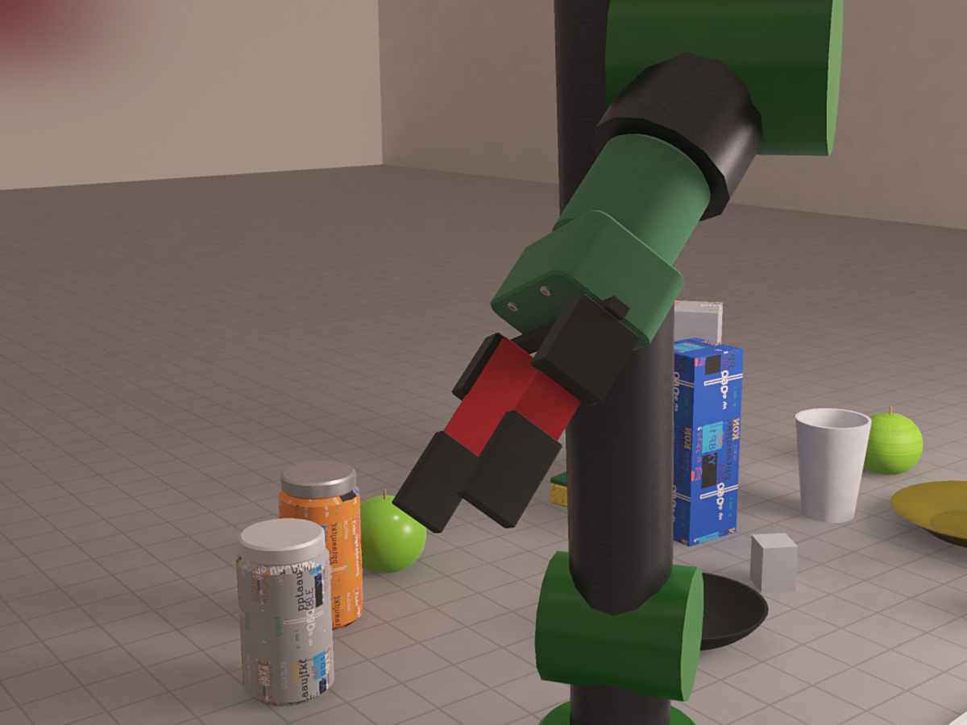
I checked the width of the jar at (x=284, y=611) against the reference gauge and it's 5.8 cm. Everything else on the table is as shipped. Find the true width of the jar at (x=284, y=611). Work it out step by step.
Actual size ≈ 5.8 cm (as stated)
There's nothing to calculate: the width is 5.8 cm.
